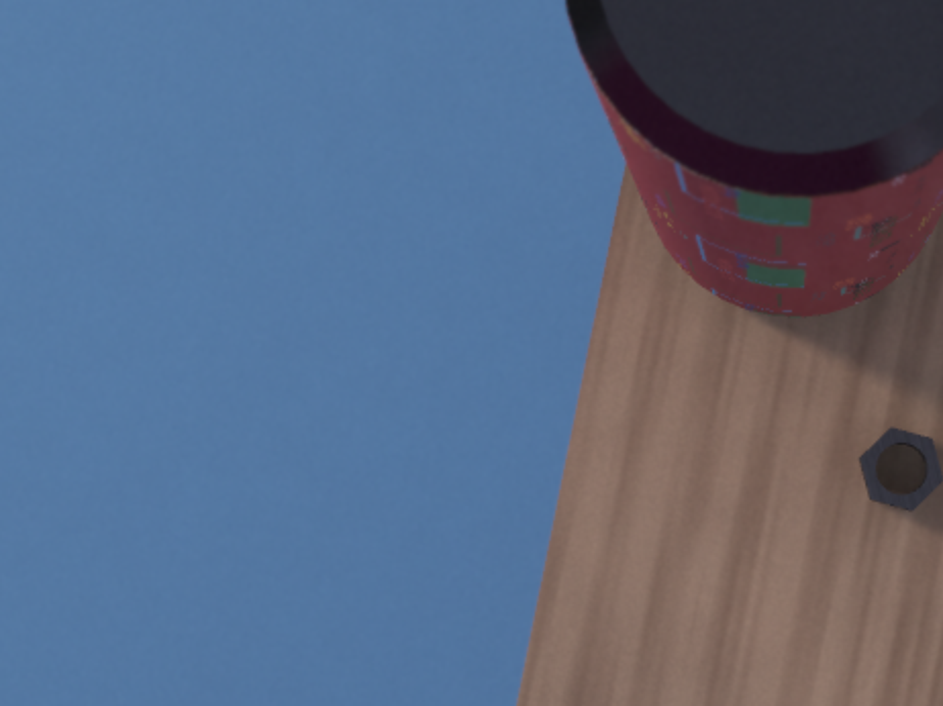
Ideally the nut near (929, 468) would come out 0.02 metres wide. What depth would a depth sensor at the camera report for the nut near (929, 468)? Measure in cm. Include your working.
True size ≈ 1.5 cm
Endpoints: (871, 499), (931, 438)
Size in the image = √((931 − 871)² + (499 − 438)²) = 86 px
Focal length ≈ 2020 px
Distance = focal length × true size ÷ size in the image = 2020 × 1.5 ÷ 86 = 35.2 cm
